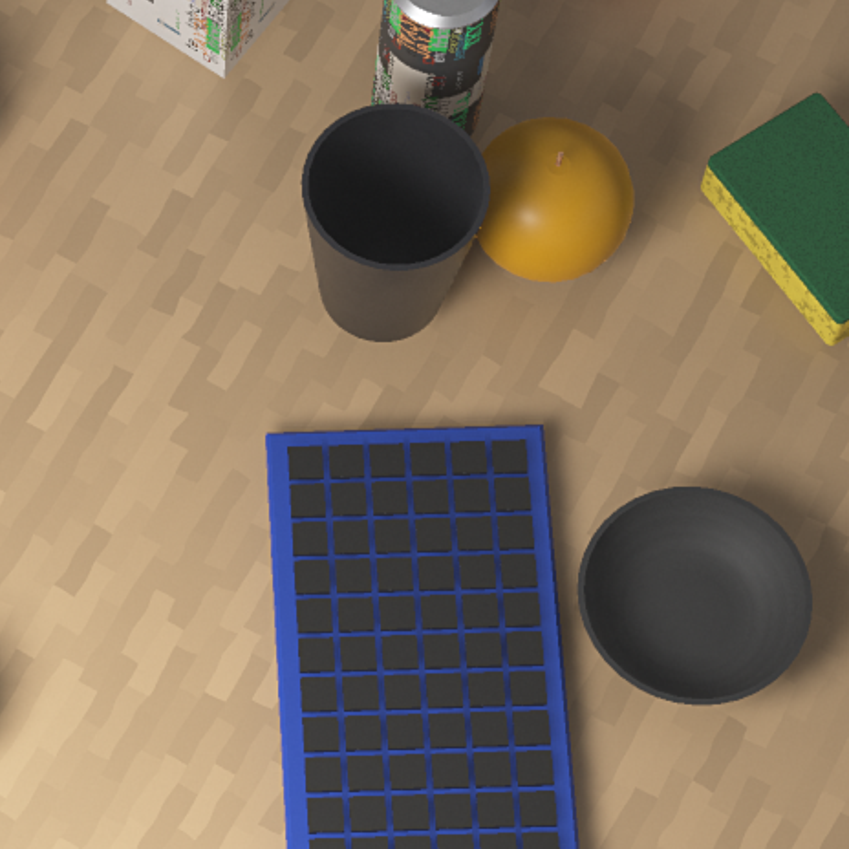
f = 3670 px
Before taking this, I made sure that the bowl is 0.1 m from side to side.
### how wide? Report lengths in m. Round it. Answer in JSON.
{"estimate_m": 0.1}

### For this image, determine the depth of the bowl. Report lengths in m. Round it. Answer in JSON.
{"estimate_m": 1.6}

